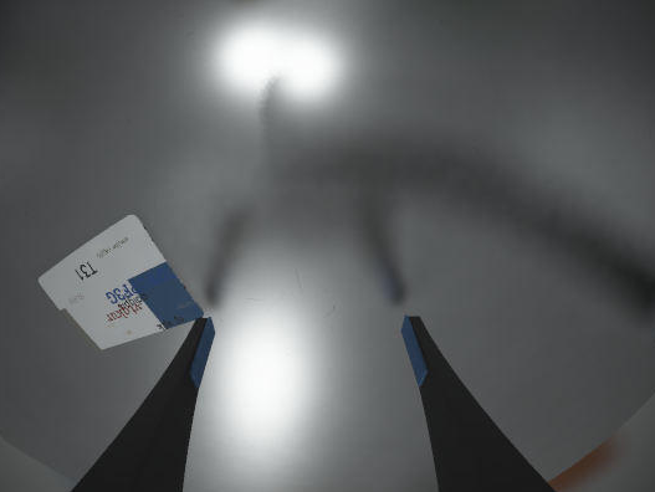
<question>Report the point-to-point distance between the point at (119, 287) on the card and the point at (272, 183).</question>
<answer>8.5 centimetres</answer>
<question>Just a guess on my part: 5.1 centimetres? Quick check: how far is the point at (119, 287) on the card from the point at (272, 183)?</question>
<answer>8.5 centimetres</answer>
